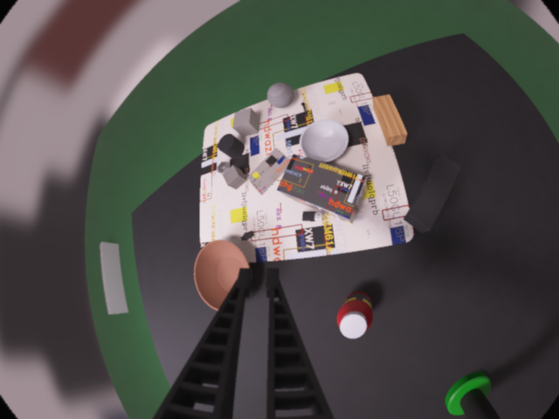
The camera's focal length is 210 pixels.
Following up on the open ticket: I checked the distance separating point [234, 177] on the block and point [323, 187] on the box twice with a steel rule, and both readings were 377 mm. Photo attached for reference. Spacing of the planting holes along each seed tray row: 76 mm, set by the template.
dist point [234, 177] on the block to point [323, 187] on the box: 377 mm.
